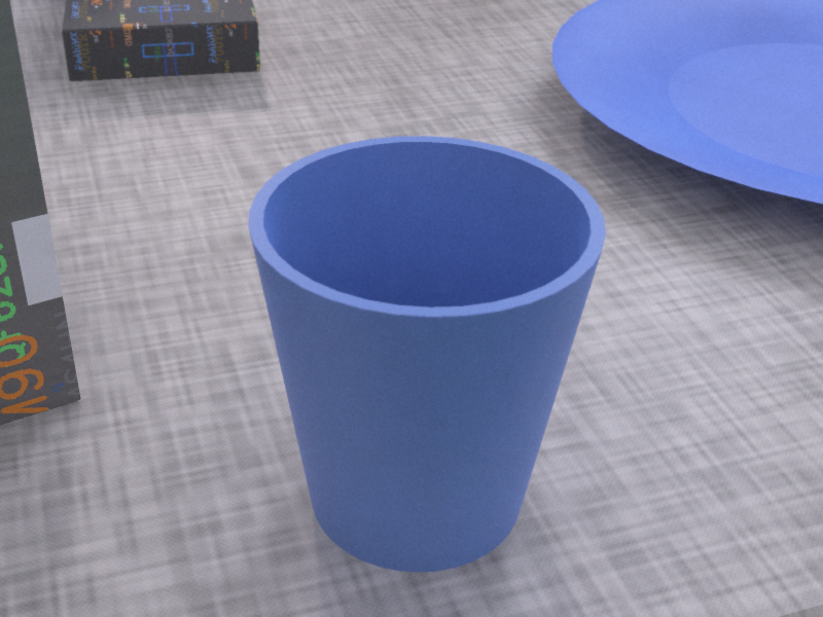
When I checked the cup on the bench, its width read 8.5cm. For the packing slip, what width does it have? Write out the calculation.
Physical span = 8.5 cm (from the question)
So the width is 8.5 cm.
